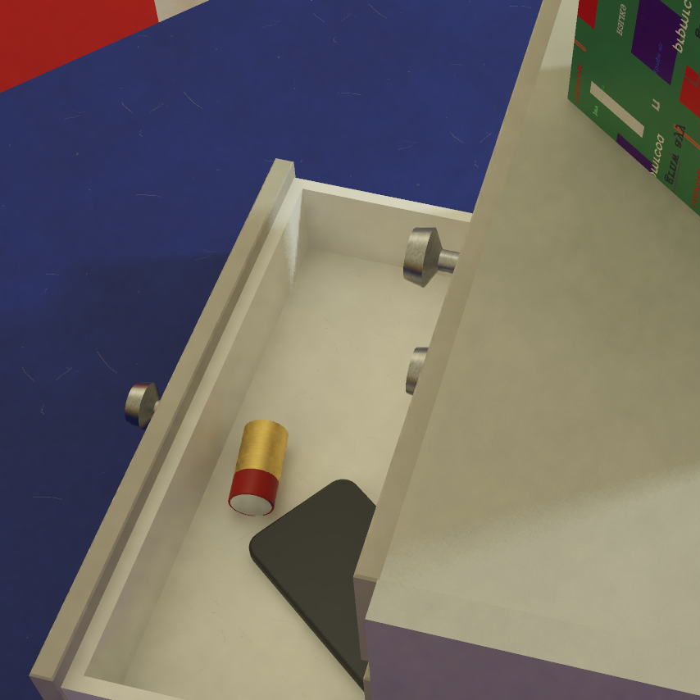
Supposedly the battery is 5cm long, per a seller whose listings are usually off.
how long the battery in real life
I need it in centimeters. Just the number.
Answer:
5.6
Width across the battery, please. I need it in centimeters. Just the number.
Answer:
2.5
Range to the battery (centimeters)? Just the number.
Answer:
72.3
